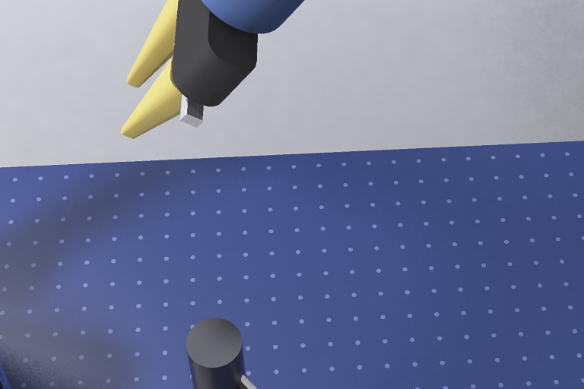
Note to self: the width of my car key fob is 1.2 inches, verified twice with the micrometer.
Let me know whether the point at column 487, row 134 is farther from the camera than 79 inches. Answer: no
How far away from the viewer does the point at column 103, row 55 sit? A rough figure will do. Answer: 59 inches
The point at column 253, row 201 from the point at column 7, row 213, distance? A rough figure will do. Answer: 8 inches
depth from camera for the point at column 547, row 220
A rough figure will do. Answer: 43 inches
